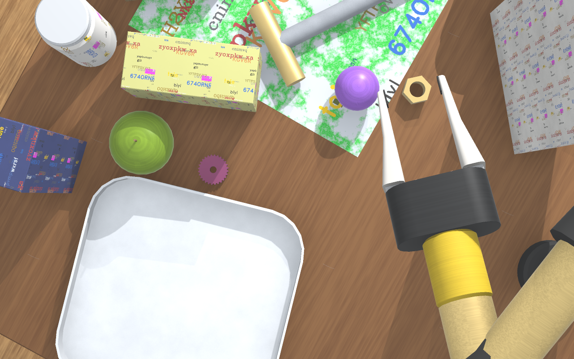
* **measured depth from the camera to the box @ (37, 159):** 88.4 centimetres
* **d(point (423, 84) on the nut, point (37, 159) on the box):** 48.6 centimetres
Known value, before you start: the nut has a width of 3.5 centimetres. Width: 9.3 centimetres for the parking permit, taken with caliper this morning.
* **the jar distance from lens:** 93.1 centimetres
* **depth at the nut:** 106.2 centimetres
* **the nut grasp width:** 3.5 centimetres
